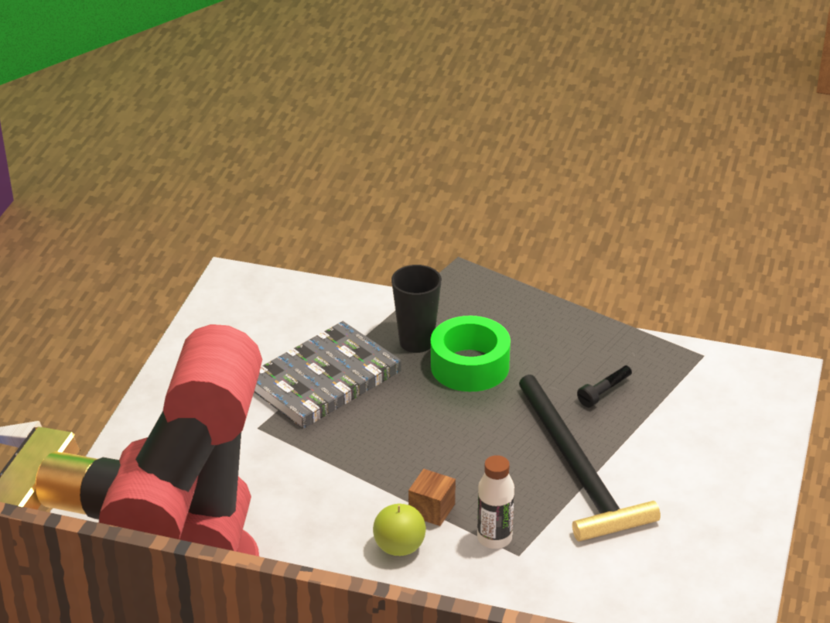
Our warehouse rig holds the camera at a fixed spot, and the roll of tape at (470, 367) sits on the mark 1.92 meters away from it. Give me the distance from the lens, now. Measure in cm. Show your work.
Distance from the camera ≈ 192.0 cm (given)
So the depth is 192.0 cm.
